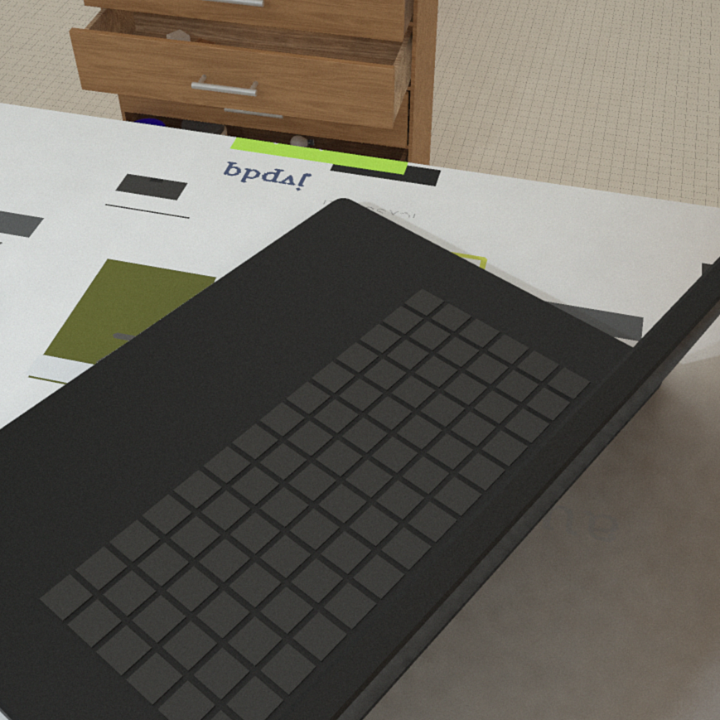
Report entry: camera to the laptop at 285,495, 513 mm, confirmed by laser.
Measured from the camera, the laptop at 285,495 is 513 mm away.
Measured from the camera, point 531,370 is 573 mm away.
